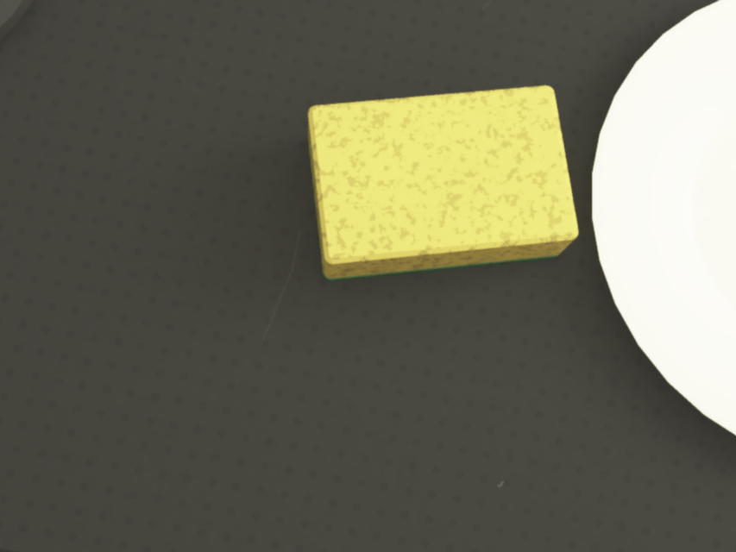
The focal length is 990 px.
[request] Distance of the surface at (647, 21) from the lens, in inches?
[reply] It's 19.4 inches away.
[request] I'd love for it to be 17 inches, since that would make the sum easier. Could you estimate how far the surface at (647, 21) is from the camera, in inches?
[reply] About 19.4 inches from the camera.
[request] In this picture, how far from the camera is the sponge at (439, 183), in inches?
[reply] 16.8 inches, roughly.
